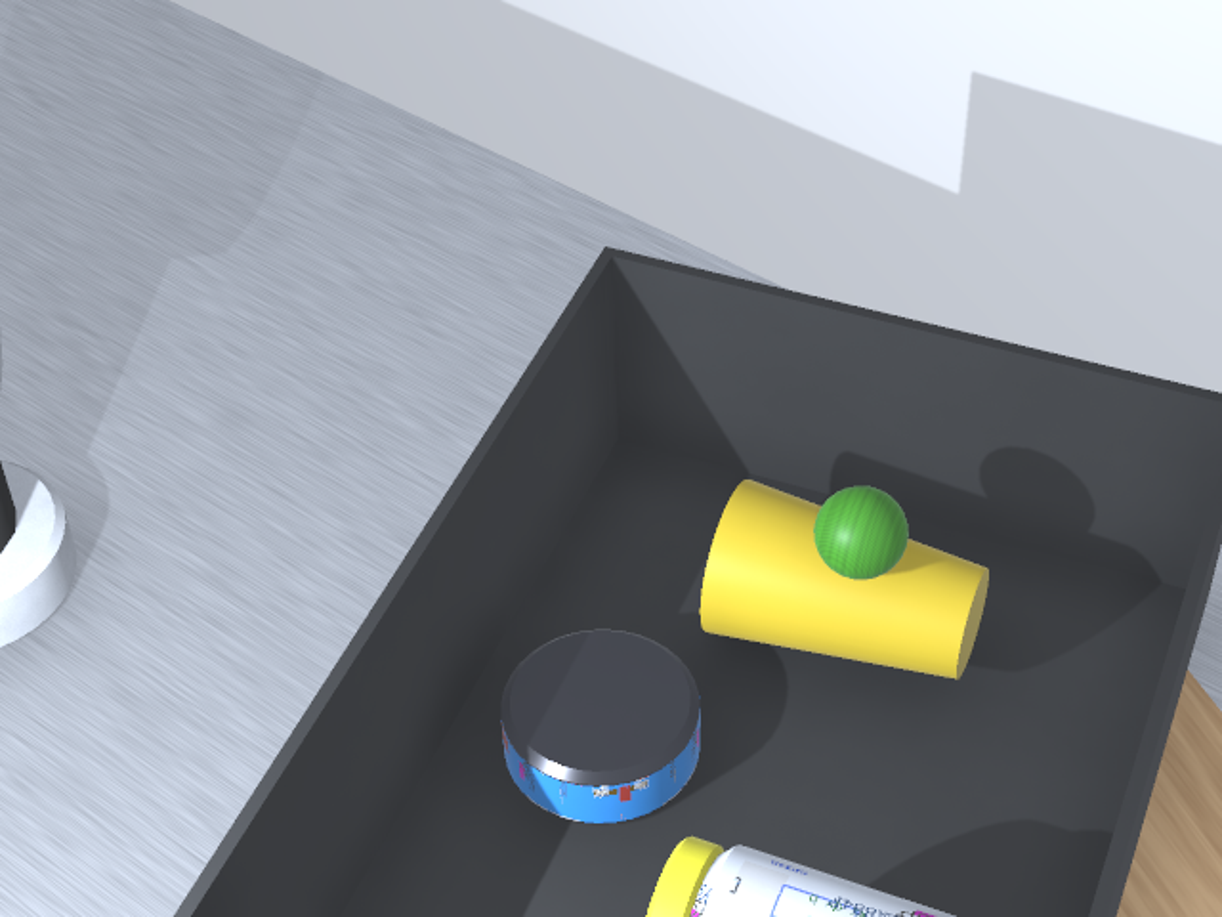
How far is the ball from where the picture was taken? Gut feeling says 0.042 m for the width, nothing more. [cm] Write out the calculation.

True size ≈ 3.8 cm
Opposite edges: (819, 553), (901, 512)
Apparent size = sqrt((901 - 819)^2 + (553 - 512)^2) = 92 px
Focal length ≈ 2180 px
Depth = focal length * true size / apparent size = 2180 * 3.8 / 92 = 90.0 cm
